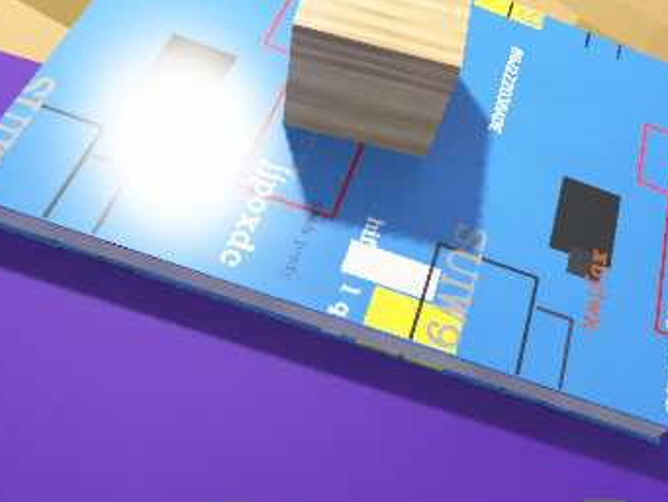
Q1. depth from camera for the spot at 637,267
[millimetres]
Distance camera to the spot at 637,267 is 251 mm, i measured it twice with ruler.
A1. 251 mm

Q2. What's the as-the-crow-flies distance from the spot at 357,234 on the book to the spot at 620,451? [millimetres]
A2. 109 mm

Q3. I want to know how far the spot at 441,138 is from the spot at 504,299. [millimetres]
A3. 62 mm

